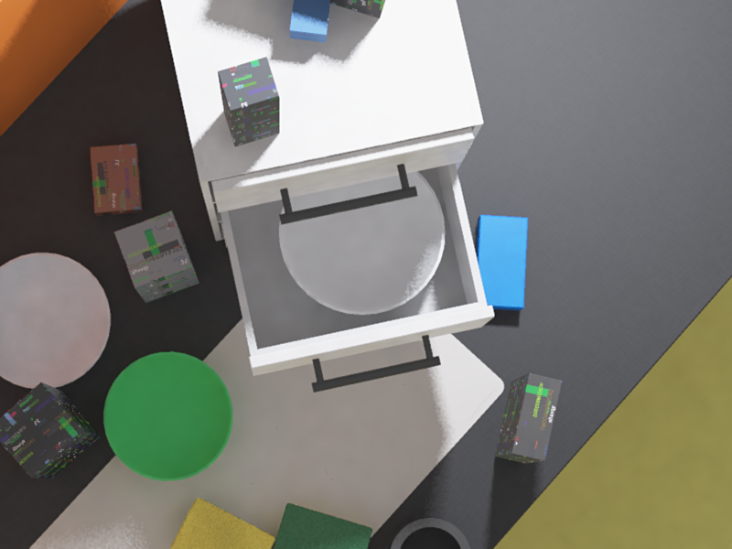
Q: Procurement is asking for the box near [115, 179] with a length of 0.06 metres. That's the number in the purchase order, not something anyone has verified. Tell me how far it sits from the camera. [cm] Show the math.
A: Real size ≈ 8.2 cm
Opposite edges: (113, 146), (118, 213)
Apparent size = sqrt((118 - 113)^2 + (213 - 146)^2) = 67 px
Focal length ≈ 2060 px
Depth = focal length * real size / apparent size = 2060 * 8.2 / 67 = 252.1 cm
